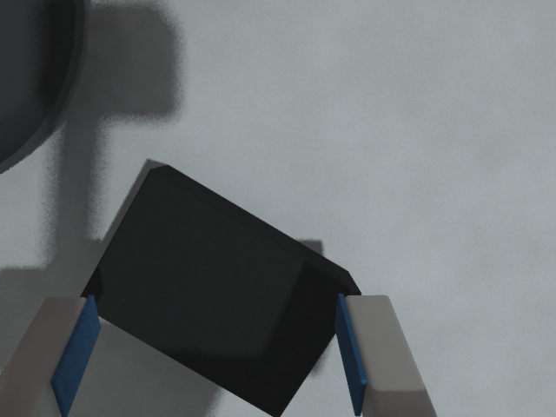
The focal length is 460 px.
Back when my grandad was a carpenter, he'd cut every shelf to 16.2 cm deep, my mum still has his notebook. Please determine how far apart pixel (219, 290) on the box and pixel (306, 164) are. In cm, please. 6.5
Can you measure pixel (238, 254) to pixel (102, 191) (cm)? 7.2
